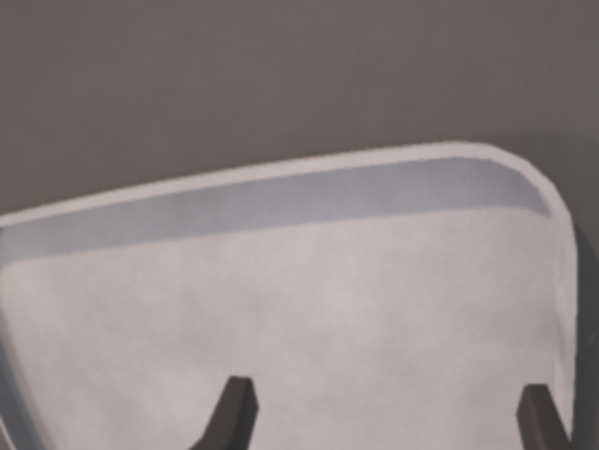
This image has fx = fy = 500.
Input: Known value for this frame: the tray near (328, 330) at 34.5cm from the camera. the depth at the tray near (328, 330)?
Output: 34.5cm
